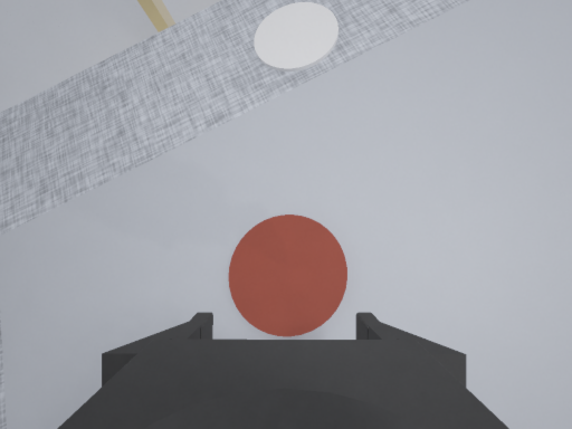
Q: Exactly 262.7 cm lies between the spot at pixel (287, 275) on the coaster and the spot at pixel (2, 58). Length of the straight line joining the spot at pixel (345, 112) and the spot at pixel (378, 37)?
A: 8.8 cm
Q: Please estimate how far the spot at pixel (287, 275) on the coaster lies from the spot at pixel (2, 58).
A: 262.7 cm
